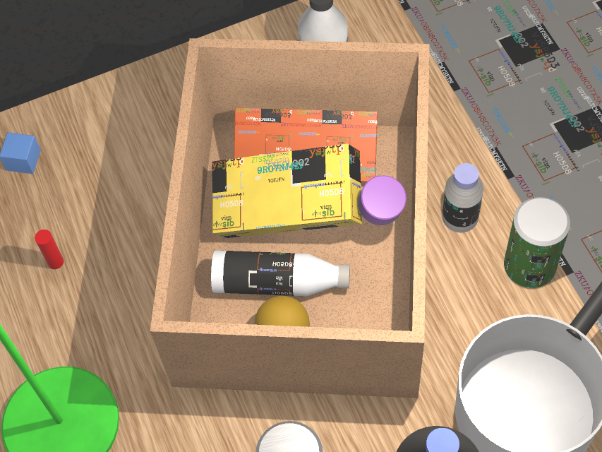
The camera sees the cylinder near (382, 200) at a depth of 1.45m.
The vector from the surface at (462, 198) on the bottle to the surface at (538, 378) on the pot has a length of 0.24m.
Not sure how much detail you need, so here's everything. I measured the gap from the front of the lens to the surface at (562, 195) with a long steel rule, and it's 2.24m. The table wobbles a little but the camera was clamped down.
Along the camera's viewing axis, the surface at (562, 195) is 2.24m out.
